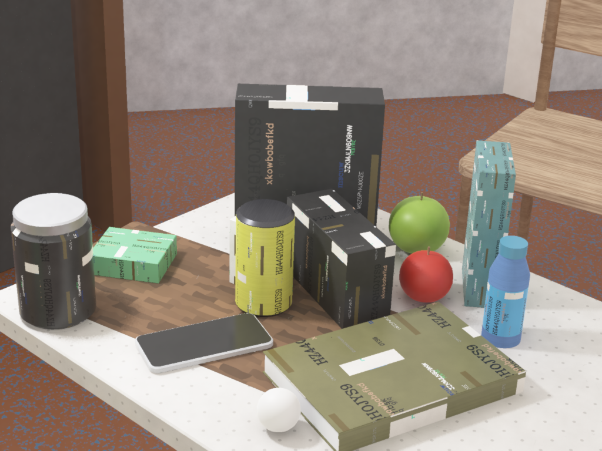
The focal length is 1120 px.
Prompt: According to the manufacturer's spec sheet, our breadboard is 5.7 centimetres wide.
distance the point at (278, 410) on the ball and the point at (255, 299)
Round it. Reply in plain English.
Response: As the crow flies, the point at (278, 410) on the ball to the point at (255, 299) is 22 centimetres.

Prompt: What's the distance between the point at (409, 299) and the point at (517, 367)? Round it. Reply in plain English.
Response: The segment joining the point at (409, 299) and the point at (517, 367) has a length of 20 centimetres.

